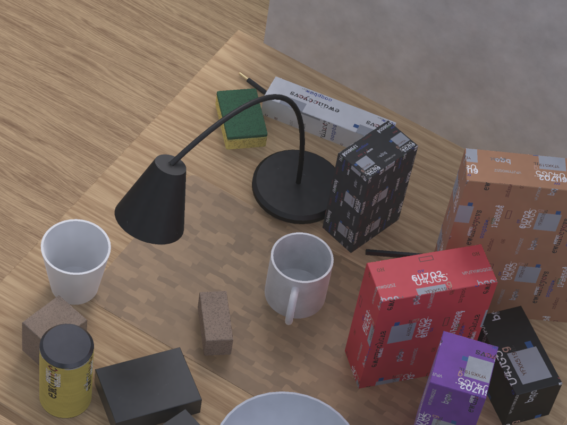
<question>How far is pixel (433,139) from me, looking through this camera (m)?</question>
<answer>2.55</answer>
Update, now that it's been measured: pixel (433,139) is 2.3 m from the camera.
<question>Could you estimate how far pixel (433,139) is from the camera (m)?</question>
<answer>2.3</answer>
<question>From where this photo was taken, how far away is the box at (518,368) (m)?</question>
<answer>2</answer>
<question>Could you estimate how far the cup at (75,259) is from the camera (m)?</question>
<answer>2.09</answer>
